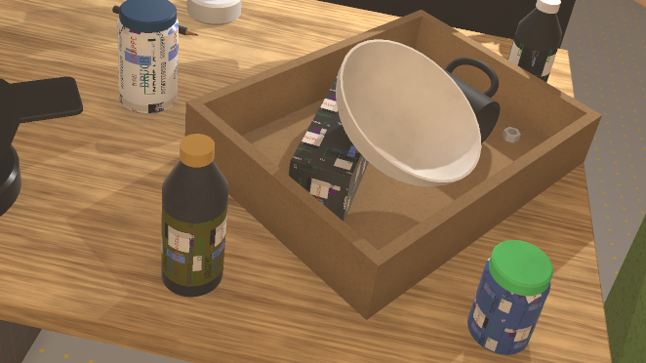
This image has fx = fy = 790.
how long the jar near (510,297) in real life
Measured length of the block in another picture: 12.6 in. About 4.2 in
